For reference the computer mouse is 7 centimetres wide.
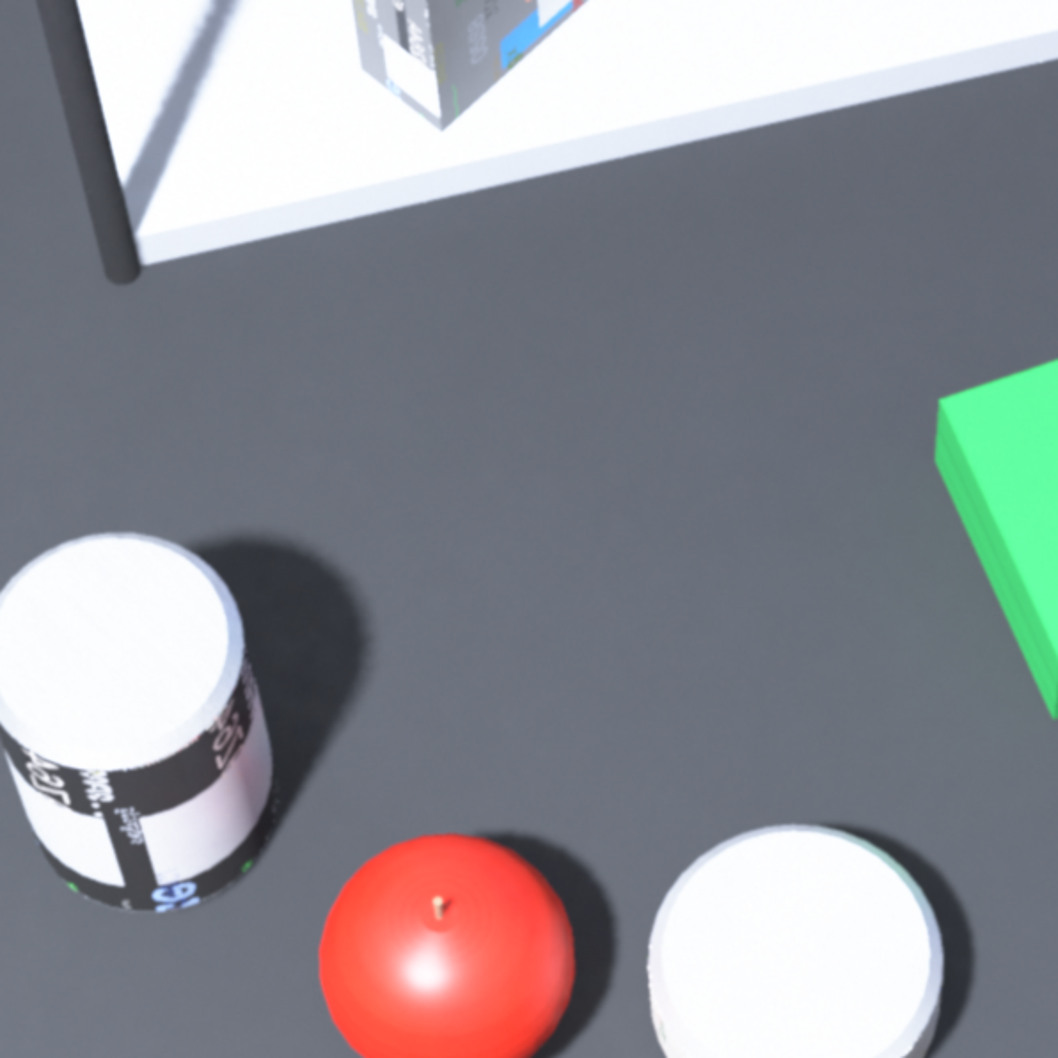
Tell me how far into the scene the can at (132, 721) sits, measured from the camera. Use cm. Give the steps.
Real size ≈ 7.2 cm
Edge pixels: (10, 763), (254, 682)
Size in the image = √((254 - 10)² + (763 - 682)²) = 257 px
Focal length ≈ 4470 px
Depth = focal length × real size / size in the image = 4470 × 7.2 / 257 = 125.2 cm
